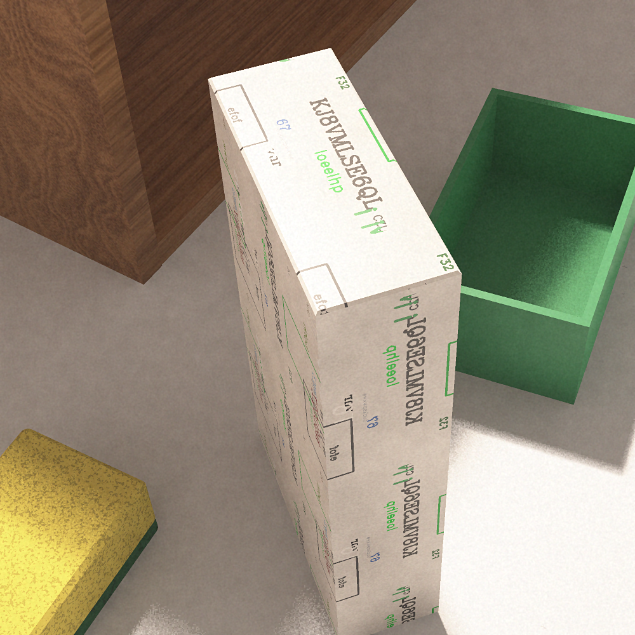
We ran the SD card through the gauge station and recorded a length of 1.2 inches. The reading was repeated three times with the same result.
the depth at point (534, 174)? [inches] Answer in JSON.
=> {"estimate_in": 21.9}
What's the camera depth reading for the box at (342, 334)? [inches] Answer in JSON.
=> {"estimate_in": 11.4}
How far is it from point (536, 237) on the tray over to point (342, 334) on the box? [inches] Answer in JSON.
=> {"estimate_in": 10.5}
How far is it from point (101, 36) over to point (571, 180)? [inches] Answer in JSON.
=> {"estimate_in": 9}
